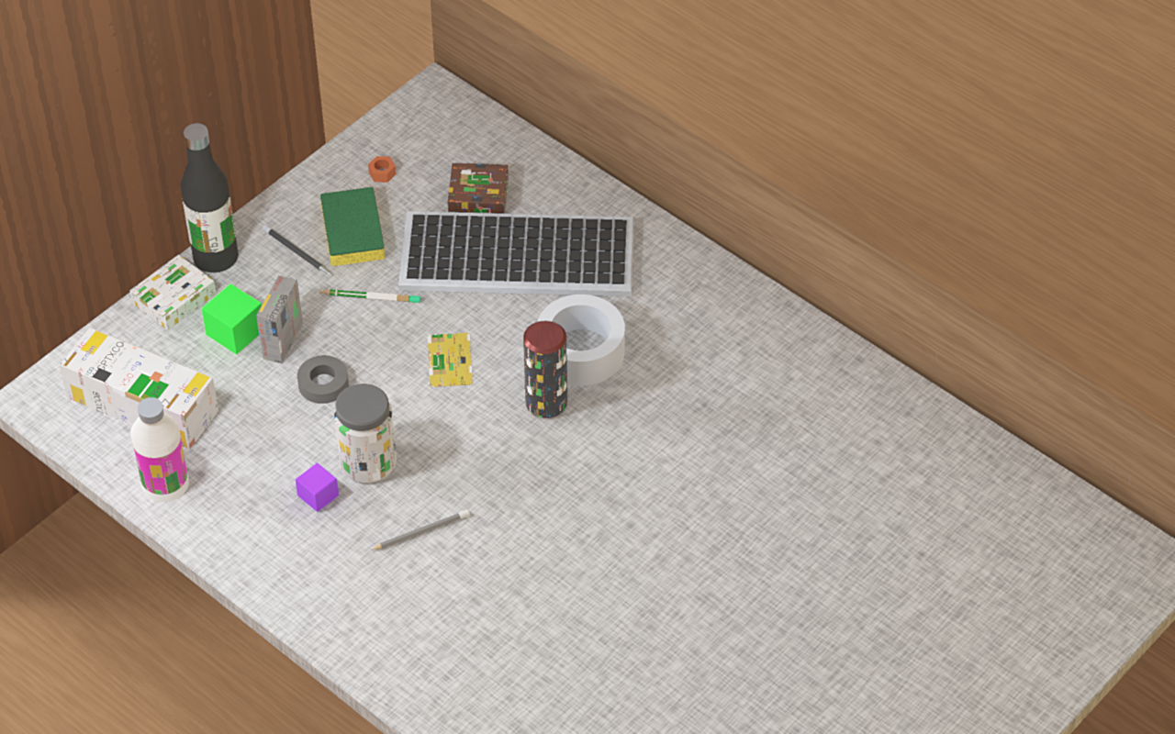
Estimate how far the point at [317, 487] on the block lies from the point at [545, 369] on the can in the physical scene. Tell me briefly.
Roughly 1 foot.
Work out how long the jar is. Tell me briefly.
0.4 feet, roughly.
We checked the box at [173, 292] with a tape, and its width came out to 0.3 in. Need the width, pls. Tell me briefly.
About 0.3 feet, going by the photo. Is 0.3 in a typo?
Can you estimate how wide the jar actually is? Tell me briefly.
0.2 feet
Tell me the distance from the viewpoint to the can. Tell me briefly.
Looks like 11.1 feet.
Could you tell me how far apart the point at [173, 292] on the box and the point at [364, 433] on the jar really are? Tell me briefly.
Roughly 1.3 feet in a straight line.
